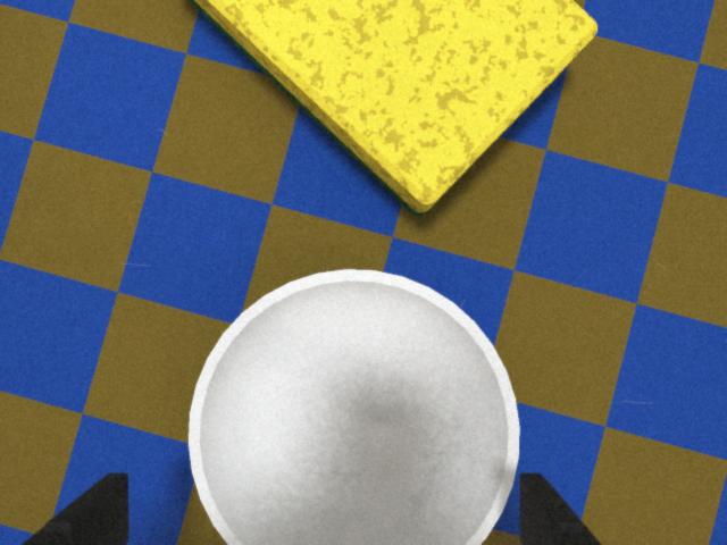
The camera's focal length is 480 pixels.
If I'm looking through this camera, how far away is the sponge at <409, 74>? That's 0.13m.
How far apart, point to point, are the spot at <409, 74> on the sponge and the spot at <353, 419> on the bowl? roughly 0.101m
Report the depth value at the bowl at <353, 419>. It's about 0.148m away.
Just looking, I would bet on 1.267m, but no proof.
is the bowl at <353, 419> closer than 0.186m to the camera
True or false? True.
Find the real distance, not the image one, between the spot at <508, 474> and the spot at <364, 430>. Looks like 0.043m.
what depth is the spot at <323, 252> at Estimated at 0.153m.
